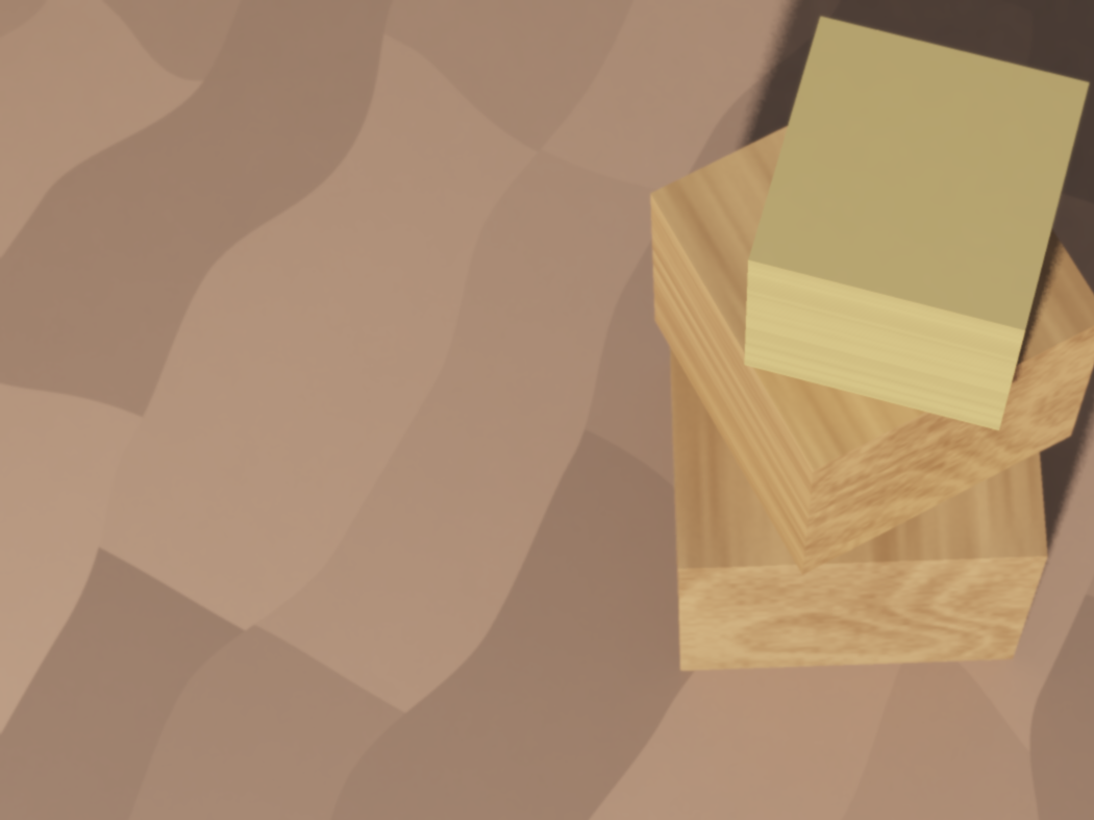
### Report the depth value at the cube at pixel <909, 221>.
31.4 cm

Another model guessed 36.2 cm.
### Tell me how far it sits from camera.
31.4 cm

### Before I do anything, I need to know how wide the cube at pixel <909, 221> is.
2.9 cm

